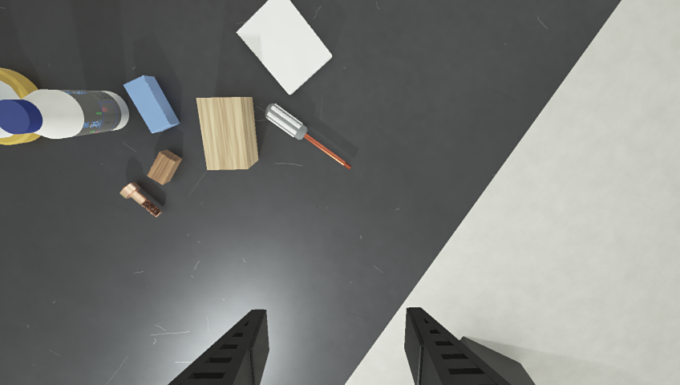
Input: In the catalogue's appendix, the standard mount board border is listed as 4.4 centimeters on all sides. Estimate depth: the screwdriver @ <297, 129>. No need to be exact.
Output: 38 centimeters
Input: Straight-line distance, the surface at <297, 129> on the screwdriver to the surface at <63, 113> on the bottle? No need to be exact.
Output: 23 centimeters
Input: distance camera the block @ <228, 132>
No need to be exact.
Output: 35 centimeters
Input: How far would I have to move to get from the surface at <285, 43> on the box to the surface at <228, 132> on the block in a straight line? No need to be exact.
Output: 12 centimeters
